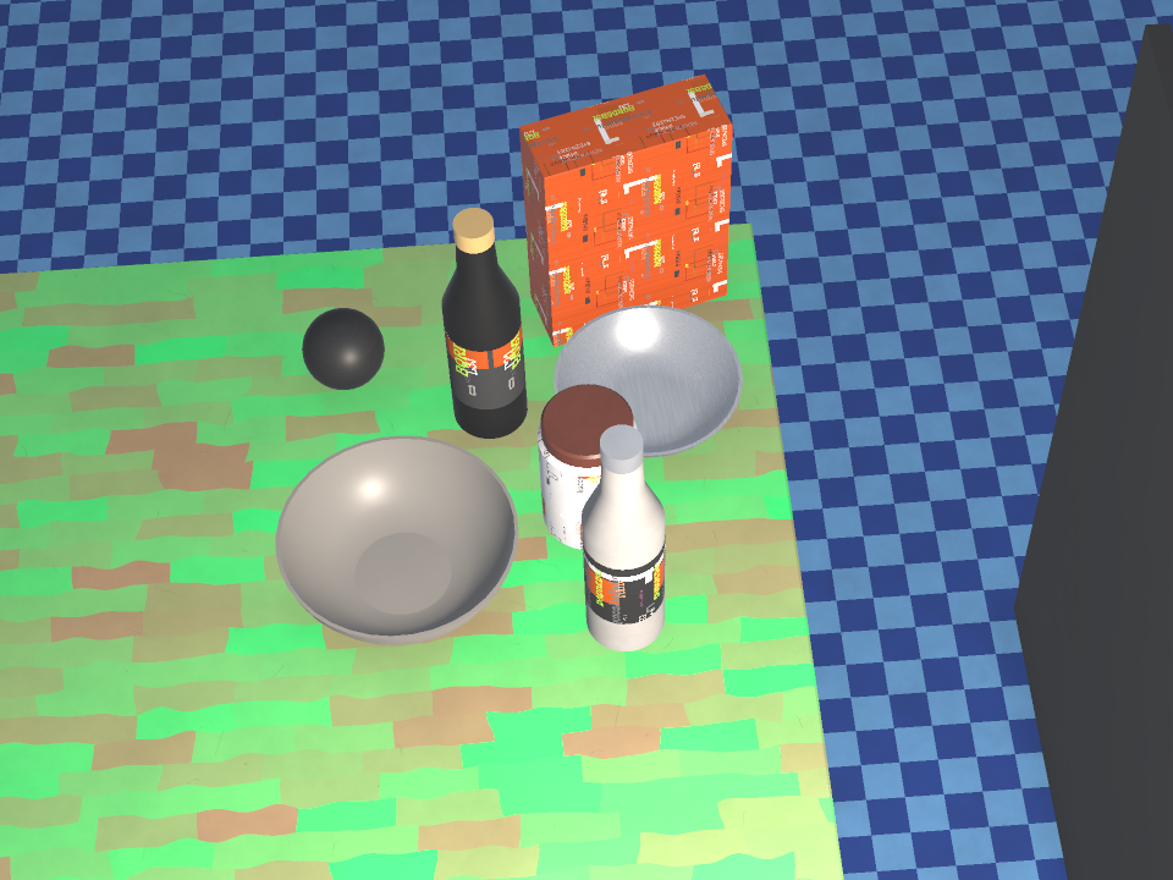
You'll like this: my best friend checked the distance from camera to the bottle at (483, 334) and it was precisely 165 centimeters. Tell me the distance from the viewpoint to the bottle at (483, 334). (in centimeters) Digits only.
165
